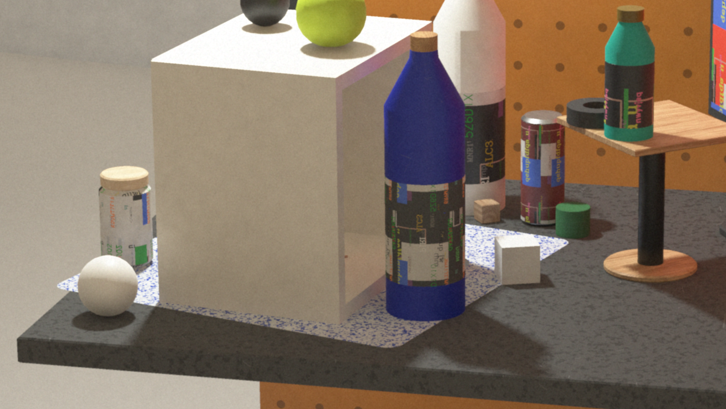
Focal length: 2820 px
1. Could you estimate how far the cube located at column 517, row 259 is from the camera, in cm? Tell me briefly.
Roughly 319 cm.
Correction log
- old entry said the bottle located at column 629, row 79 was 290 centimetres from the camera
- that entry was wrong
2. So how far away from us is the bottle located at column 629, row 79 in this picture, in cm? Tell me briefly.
Roughly 311 cm from the viewpoint.
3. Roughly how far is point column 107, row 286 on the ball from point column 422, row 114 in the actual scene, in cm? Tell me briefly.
Approximately 39 cm.
